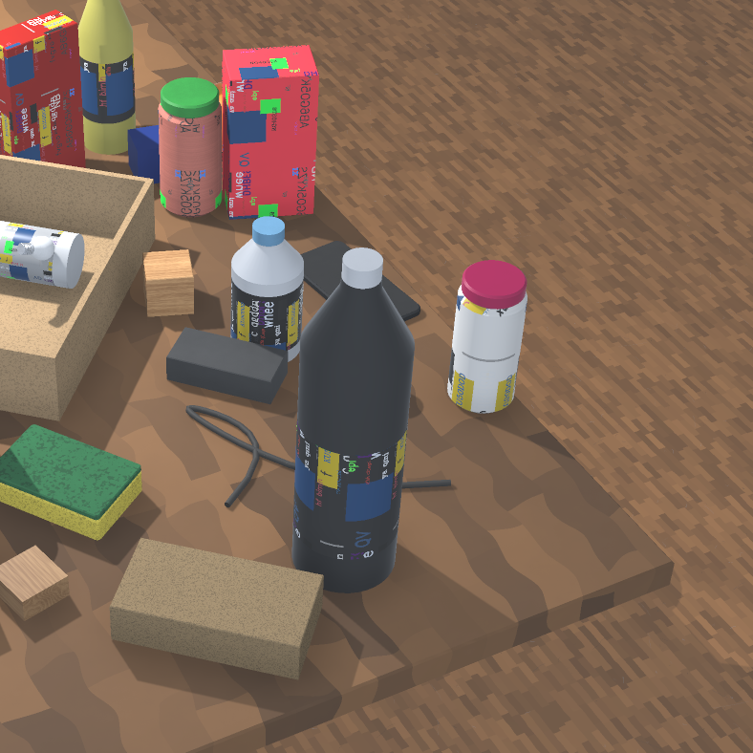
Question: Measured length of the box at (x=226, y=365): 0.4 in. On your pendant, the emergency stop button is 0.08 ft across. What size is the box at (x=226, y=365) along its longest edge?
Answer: 0.4 in can't be right. It looks like about 0.4 ft.

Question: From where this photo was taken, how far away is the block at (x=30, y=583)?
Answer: 4.8 ft

